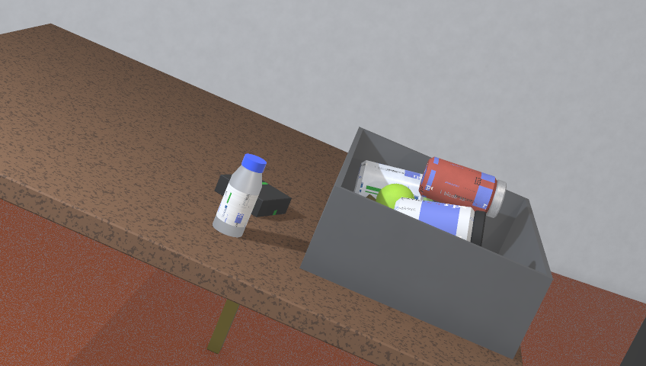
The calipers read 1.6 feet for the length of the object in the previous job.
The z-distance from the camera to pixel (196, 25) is 16 feet.
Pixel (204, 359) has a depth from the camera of 10 feet.
